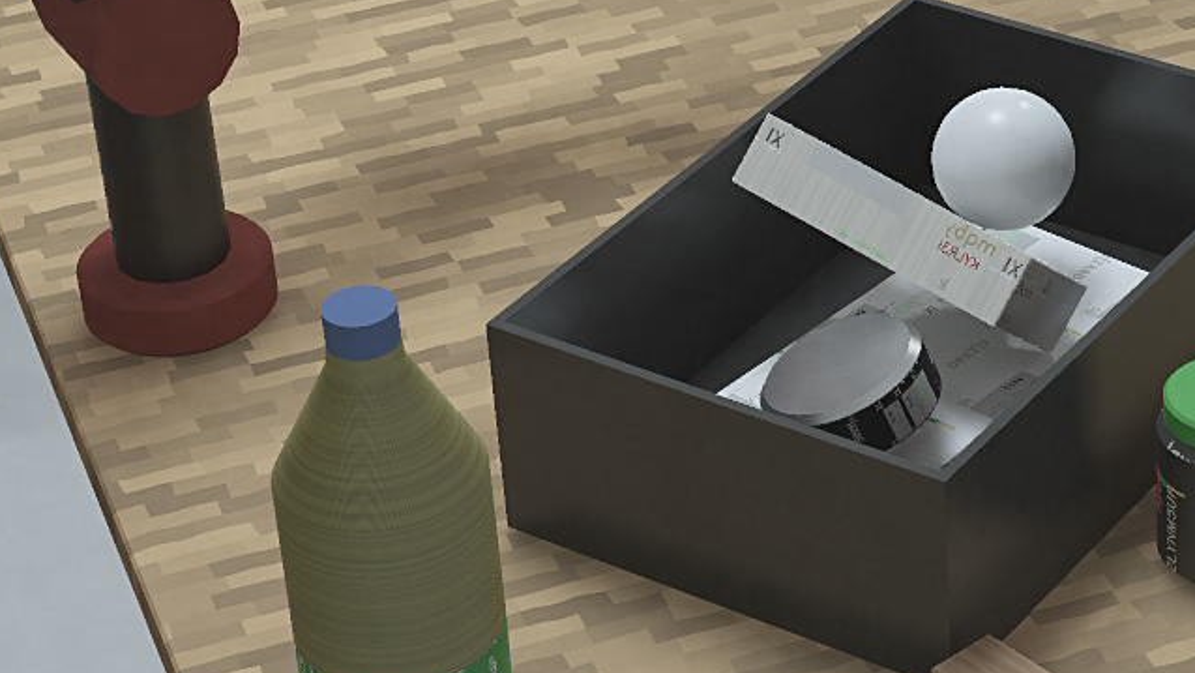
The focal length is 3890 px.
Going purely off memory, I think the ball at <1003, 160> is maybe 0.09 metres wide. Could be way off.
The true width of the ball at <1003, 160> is 0.07 metres.
